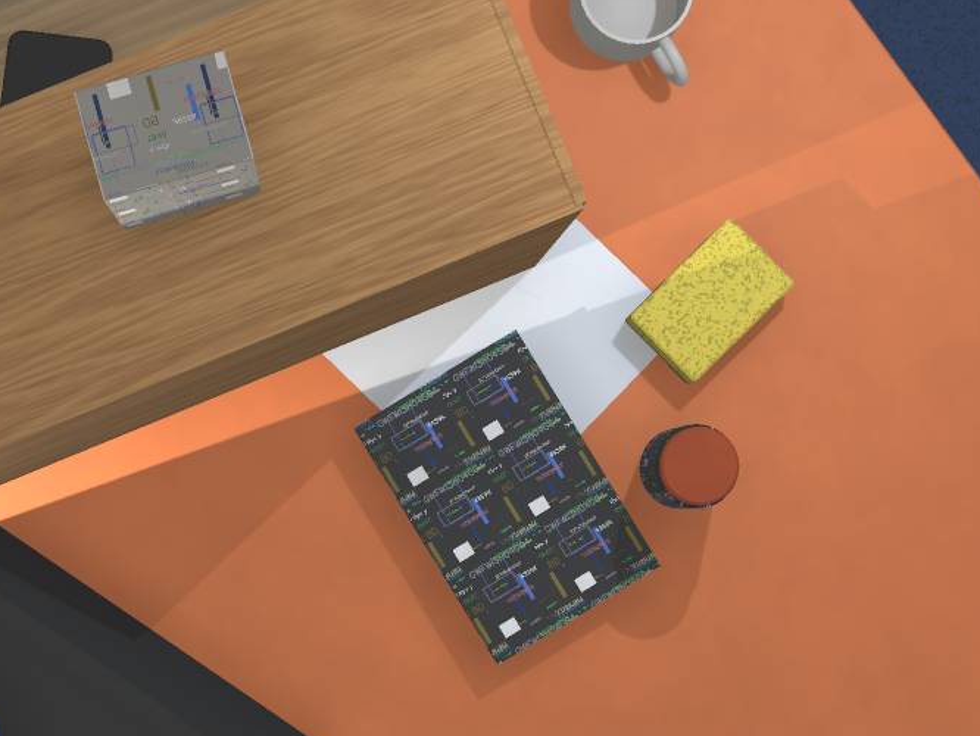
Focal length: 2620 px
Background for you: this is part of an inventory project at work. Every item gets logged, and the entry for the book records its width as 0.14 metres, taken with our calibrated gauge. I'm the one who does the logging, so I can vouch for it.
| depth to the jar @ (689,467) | 1.85 metres. |
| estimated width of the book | 0.14 metres. |
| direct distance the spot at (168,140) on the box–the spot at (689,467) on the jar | 0.57 metres. |
